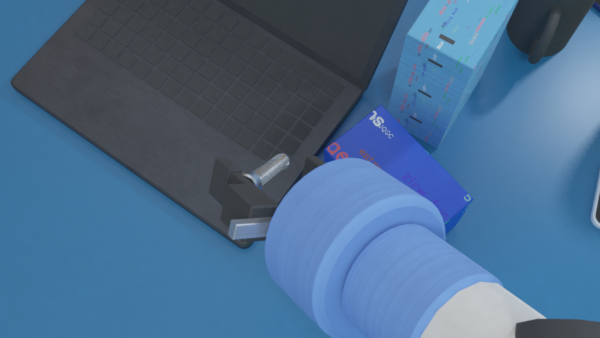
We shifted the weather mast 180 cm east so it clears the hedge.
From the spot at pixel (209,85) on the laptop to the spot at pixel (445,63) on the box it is 25.6 cm.
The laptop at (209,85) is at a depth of 73.8 cm.
